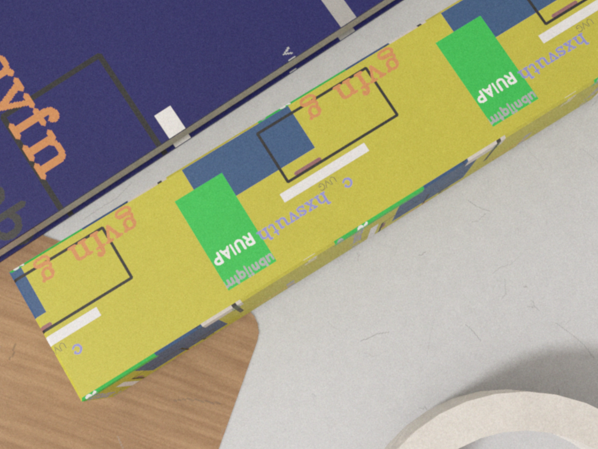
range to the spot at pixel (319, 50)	0.276 m
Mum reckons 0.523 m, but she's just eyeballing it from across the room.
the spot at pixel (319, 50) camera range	0.276 m
